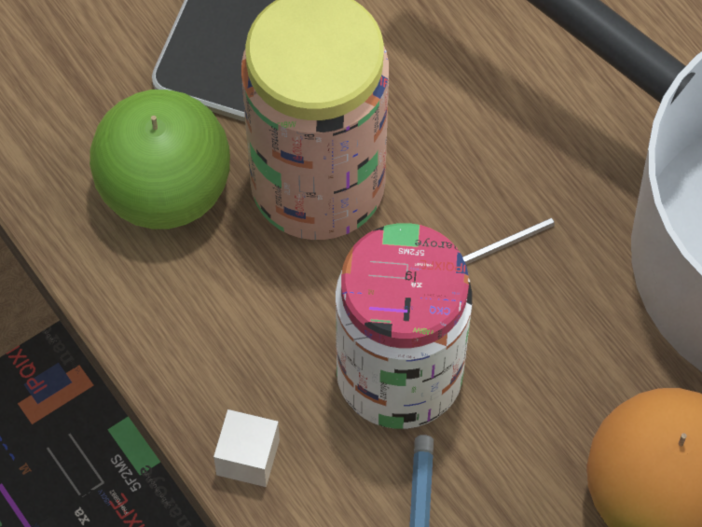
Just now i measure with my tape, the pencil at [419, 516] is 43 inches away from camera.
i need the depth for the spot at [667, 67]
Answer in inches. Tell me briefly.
43.3 inches.

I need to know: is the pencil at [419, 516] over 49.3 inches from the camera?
nope

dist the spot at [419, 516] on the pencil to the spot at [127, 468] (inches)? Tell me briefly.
38.5 inches

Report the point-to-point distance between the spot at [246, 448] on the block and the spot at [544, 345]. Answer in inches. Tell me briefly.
6.5 inches

